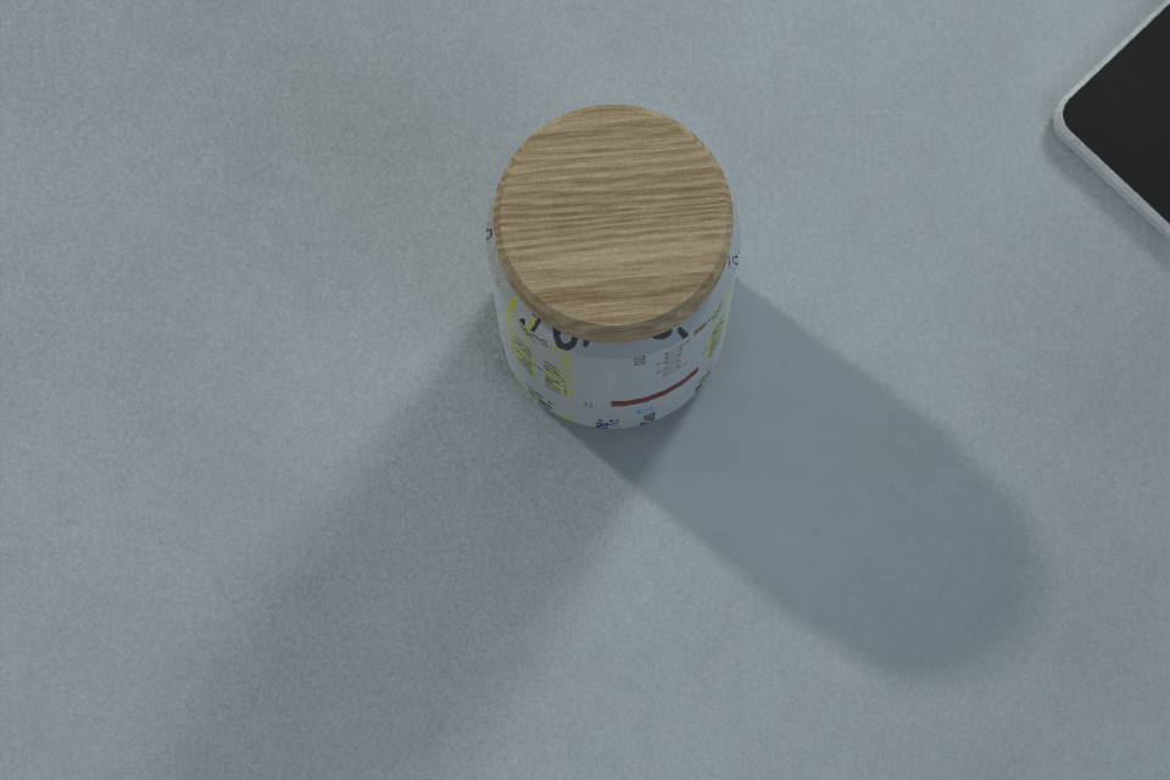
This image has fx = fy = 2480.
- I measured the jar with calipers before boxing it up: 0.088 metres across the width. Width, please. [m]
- 0.088 metres.
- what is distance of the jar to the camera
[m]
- 0.859 metres.
